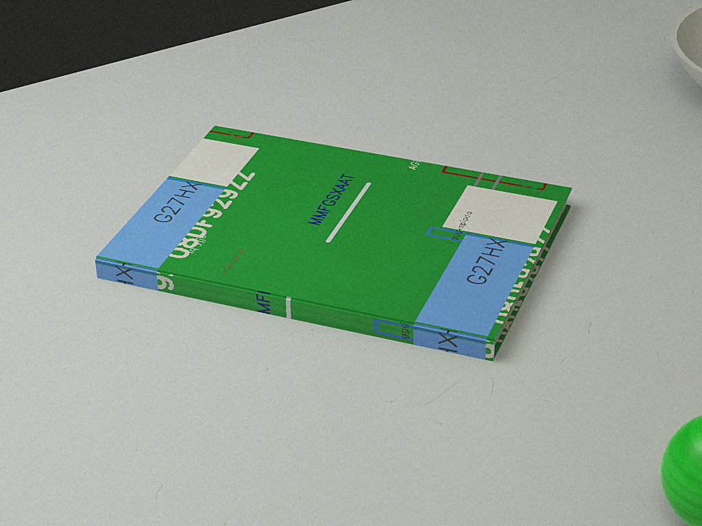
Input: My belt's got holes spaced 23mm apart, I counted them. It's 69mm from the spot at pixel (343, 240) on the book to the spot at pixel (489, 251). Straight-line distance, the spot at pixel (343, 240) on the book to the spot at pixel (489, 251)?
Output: 69mm.
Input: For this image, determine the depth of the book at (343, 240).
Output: ~767mm.
